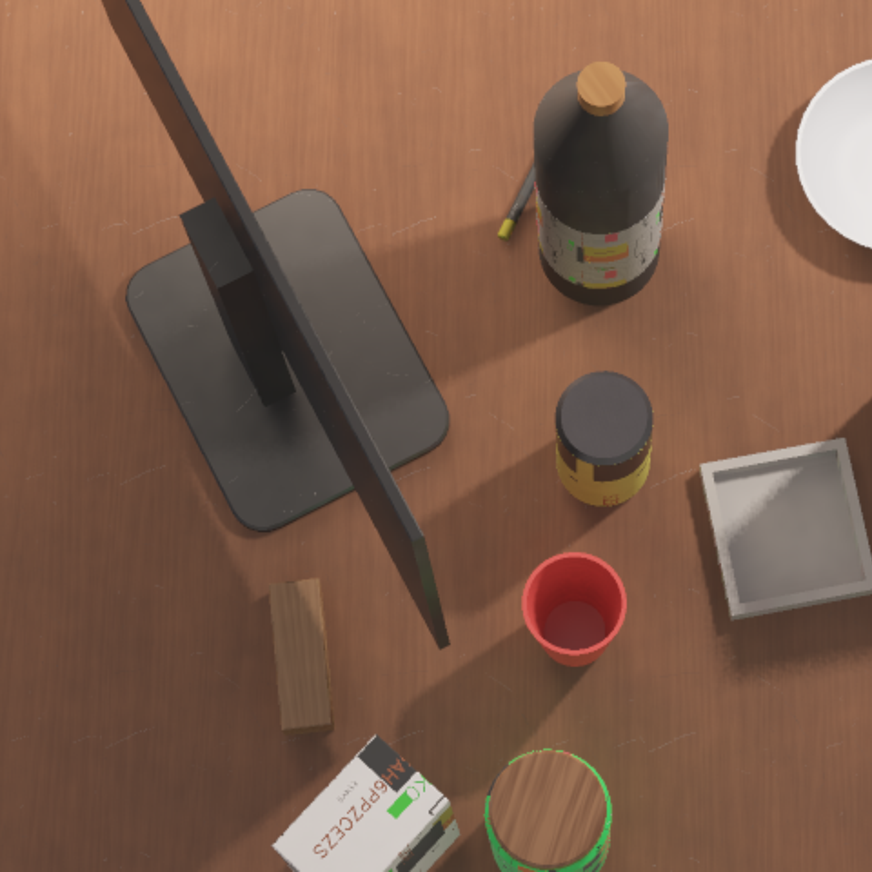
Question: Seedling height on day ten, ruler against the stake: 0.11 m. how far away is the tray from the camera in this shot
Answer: about 2 m

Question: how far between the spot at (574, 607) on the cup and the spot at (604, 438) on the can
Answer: about 0.15 m

